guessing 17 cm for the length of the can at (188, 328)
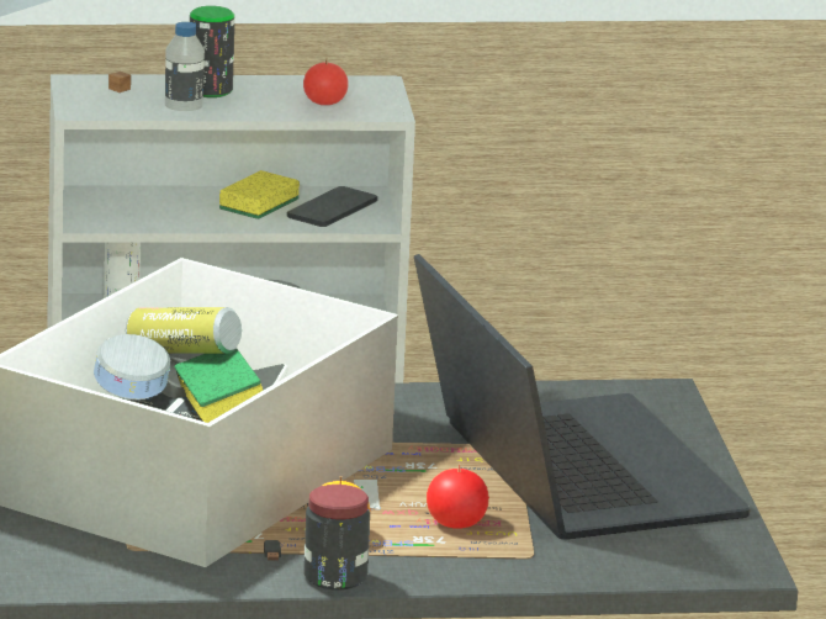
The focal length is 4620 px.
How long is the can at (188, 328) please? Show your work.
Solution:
Distance ≈ 531.5 cm
Endpoints: (126, 330), (241, 330)
Apparent span = 241 - 126 = 115 px
Real span = distance × apparent span / focal length = 531.5 × 115 / 4620 = 13.2 cm
